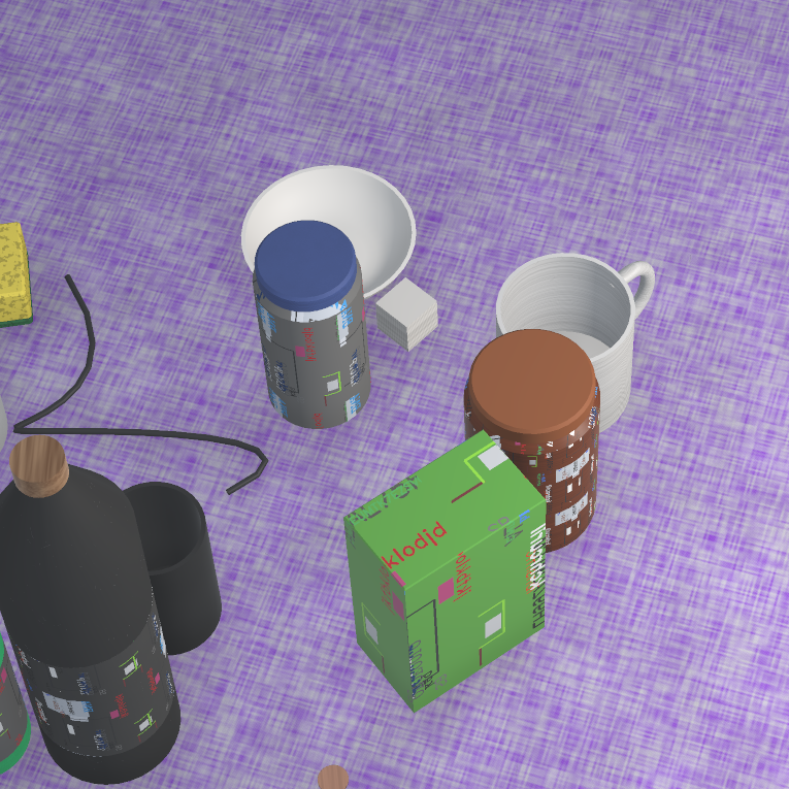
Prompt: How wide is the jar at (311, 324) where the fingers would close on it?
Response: 0.07m

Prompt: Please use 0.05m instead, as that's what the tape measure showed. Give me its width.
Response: 0.05m

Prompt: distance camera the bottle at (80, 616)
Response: 1.09m

